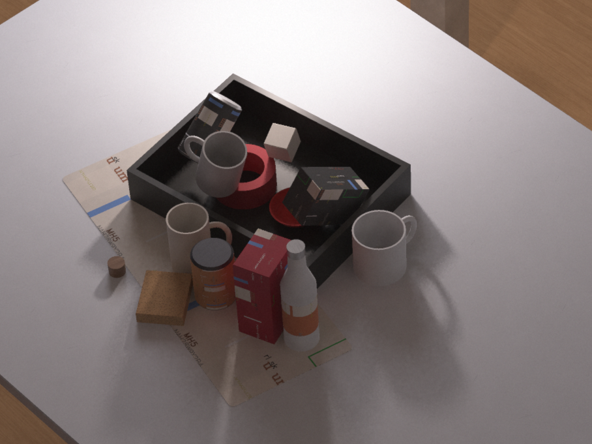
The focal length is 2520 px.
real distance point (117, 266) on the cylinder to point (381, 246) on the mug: 0.46 m
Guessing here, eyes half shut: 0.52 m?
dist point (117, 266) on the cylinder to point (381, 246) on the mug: 0.46 m
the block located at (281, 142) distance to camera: 4.43 m
